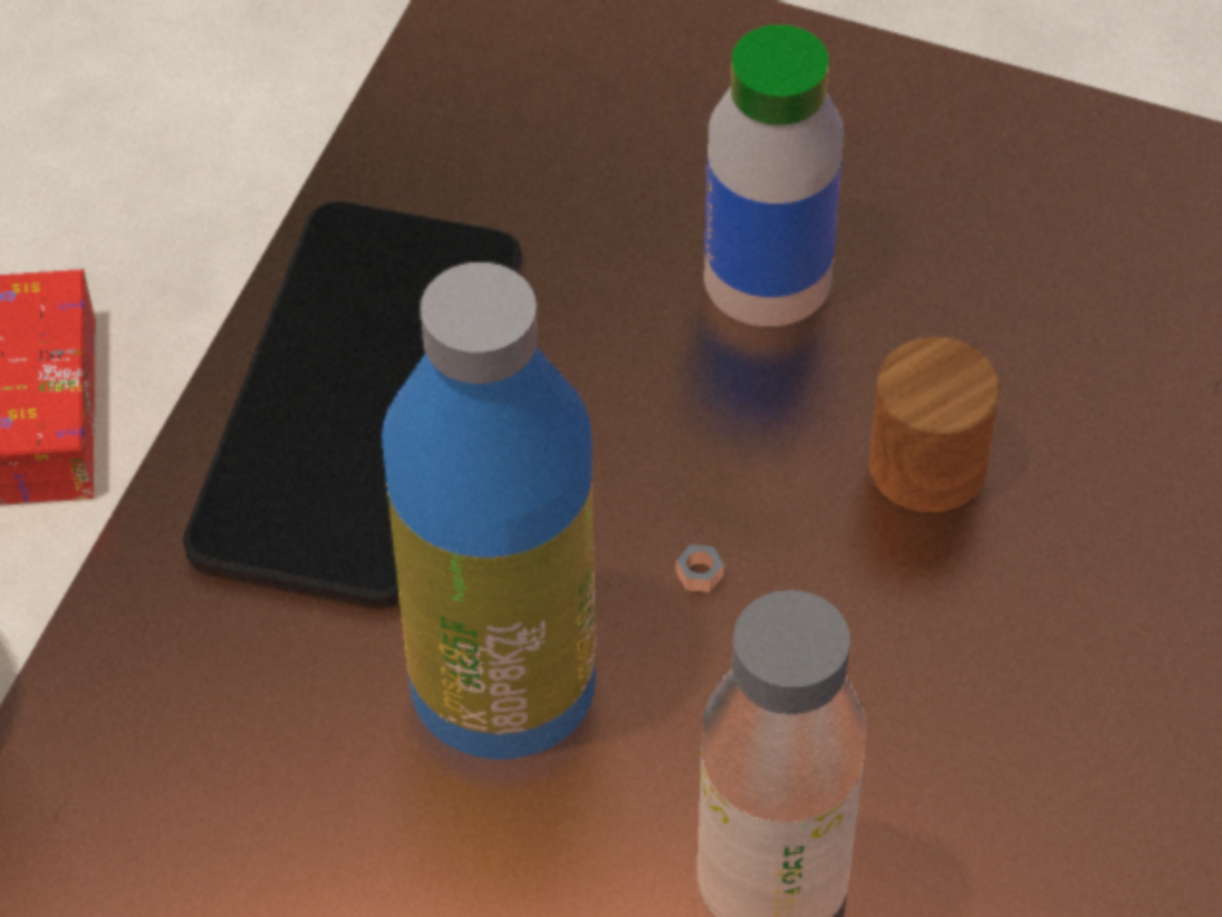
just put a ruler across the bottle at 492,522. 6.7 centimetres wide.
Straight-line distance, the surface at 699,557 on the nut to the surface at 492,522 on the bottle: 18.2 centimetres.
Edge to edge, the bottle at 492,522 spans 6.7 centimetres.
